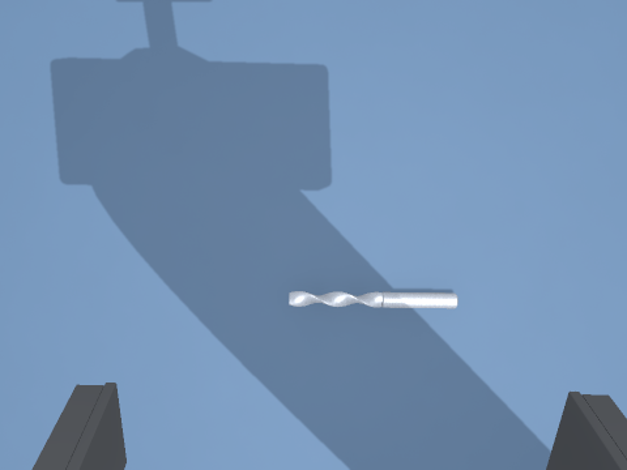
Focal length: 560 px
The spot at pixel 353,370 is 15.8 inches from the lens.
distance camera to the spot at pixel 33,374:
15.4 inches
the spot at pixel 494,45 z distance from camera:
15.6 inches
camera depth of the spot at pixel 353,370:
15.8 inches
